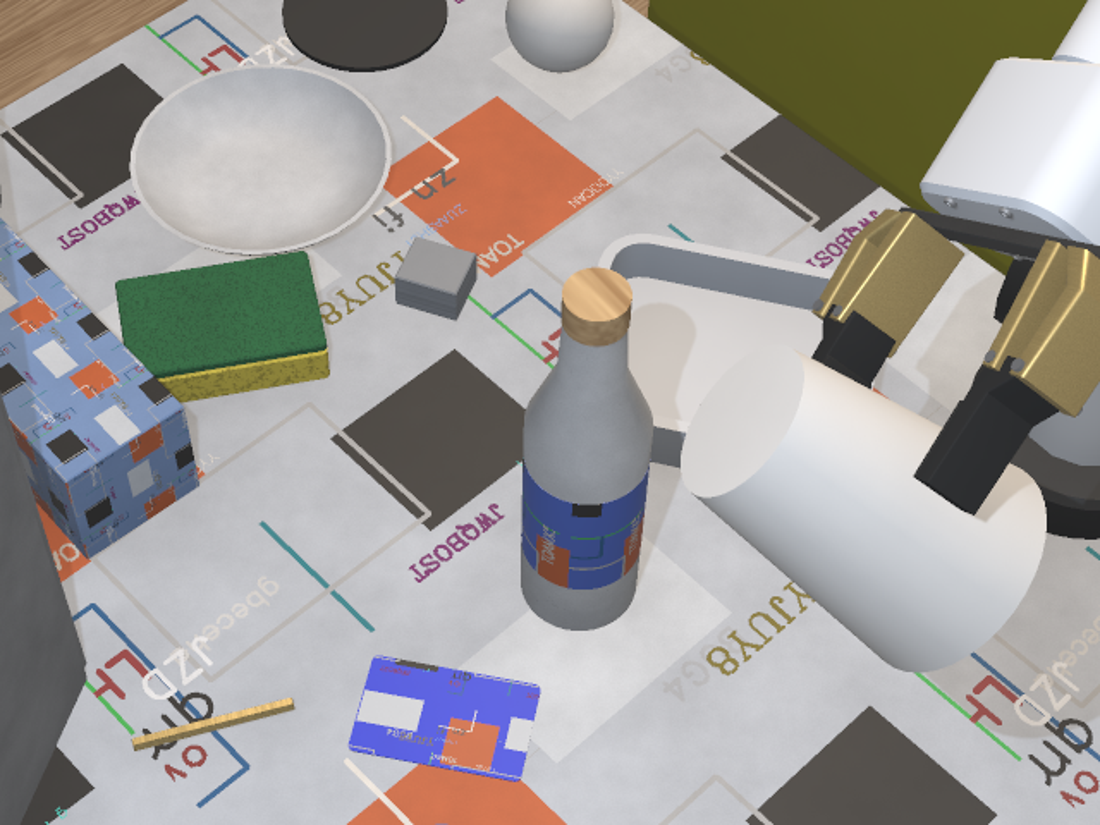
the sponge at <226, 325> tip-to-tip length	4.2 inches
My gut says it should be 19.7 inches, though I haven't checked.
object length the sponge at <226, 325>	4.2 inches
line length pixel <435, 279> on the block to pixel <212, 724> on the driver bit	11.3 inches
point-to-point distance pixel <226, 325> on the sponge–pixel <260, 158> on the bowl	6 inches
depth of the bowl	48.4 inches
